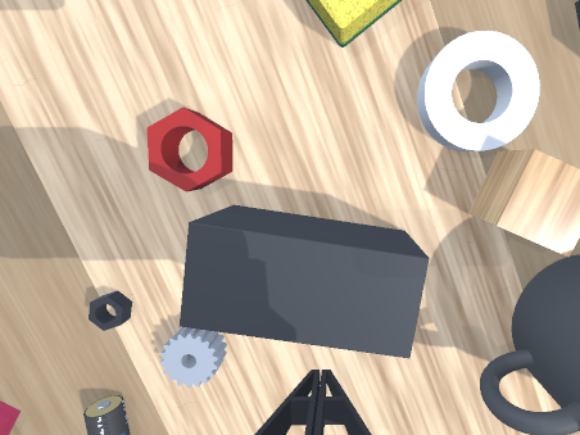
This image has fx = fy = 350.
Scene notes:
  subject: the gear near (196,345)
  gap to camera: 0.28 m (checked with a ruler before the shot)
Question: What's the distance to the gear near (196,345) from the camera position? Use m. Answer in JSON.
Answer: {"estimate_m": 0.28}

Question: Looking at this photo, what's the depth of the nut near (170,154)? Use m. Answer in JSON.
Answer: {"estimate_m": 0.267}

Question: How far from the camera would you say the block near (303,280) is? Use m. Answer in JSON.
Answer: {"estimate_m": 0.198}

